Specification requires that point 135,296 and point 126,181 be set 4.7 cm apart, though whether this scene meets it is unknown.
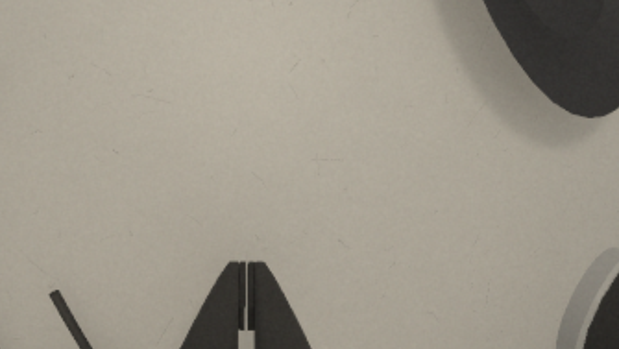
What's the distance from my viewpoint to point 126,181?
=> 12.8 cm from the camera.
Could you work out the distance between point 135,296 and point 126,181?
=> It comes to 4.2 cm.
